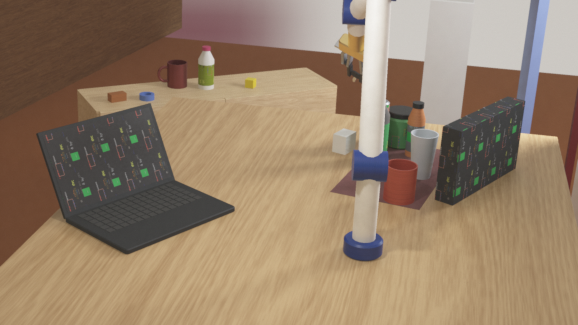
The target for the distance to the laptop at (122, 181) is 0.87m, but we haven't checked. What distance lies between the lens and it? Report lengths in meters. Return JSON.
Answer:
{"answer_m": 2.12}
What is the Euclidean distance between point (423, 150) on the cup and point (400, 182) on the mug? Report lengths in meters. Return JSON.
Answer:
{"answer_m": 0.17}
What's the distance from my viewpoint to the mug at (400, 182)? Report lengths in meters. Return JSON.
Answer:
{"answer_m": 2.15}
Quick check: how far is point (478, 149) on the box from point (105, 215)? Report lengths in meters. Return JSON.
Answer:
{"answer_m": 0.88}
